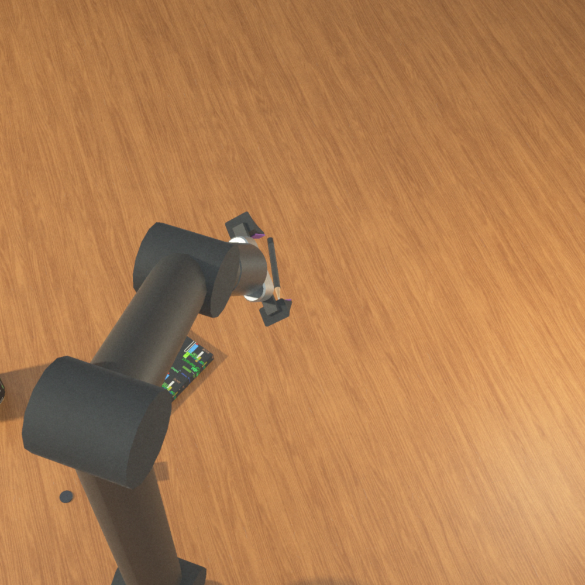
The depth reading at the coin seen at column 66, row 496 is 59 inches.
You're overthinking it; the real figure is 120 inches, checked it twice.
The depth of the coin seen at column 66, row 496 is 120 inches.
